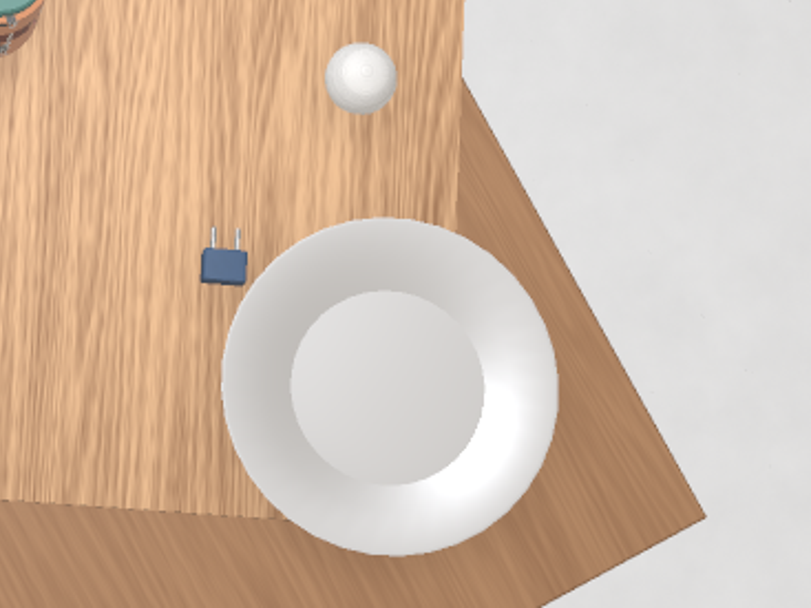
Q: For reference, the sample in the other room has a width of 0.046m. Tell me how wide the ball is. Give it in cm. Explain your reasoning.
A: Depth ≈ 329.6 cm
Edges: (335, 103), (385, 53)
Span in the image = sqrt((385 - 335)^2 + (103 - 53)^2) = 71 px
Focal length ≈ 4210 px
True span = depth * span in the image / focal length = 329.6 * 71 / 4210 = 5.6 cm
